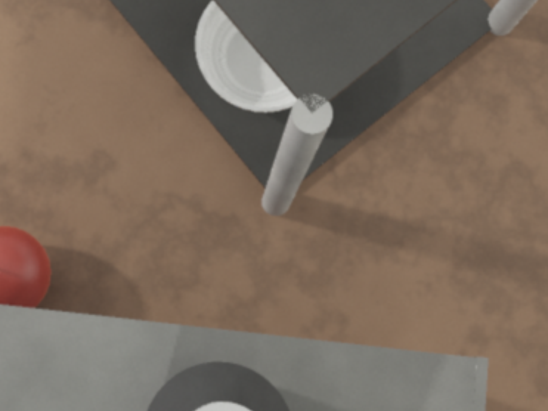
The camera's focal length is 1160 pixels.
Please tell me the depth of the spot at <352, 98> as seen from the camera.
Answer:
0.901 m
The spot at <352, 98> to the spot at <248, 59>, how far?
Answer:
0.086 m
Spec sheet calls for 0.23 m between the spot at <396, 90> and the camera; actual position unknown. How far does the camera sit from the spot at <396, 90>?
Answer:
0.904 m
